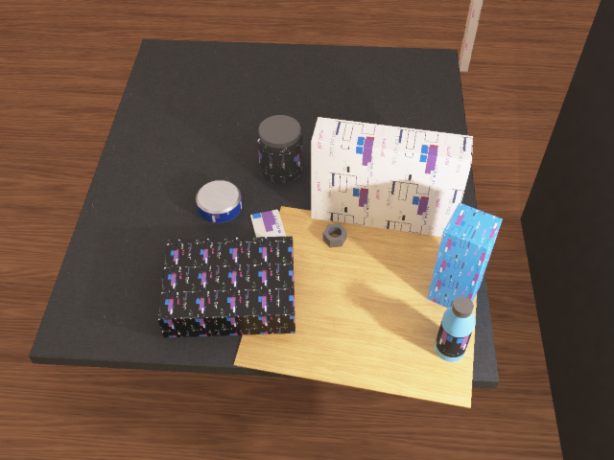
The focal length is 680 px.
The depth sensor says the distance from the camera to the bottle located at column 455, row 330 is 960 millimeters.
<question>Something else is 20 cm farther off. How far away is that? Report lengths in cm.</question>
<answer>116 cm</answer>
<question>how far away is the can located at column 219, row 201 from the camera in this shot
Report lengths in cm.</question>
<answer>about 119.2 cm</answer>
